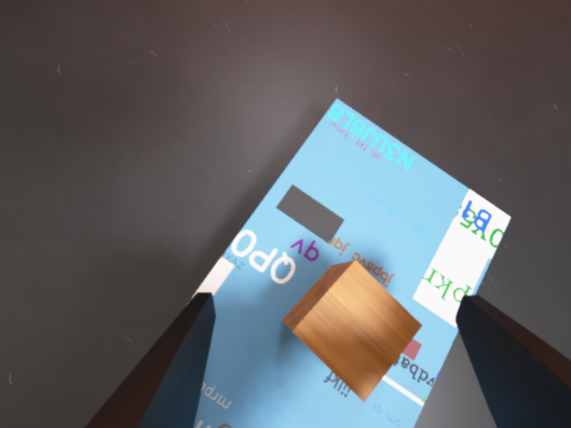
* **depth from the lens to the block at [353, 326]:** 12.2 cm
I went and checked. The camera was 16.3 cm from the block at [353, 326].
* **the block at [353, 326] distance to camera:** 16.3 cm
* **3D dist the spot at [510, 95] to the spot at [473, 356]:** 29.4 cm
